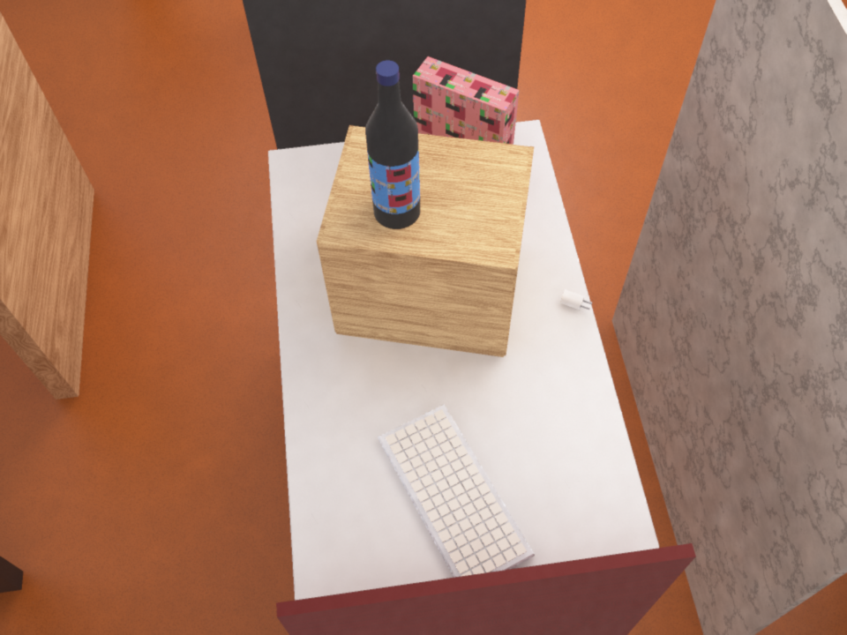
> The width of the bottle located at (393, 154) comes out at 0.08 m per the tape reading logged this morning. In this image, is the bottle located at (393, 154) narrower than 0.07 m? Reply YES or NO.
NO.
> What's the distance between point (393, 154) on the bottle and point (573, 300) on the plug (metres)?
0.6 m.
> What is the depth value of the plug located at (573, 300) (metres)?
1.81 m.
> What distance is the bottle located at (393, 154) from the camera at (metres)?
1.38 m.
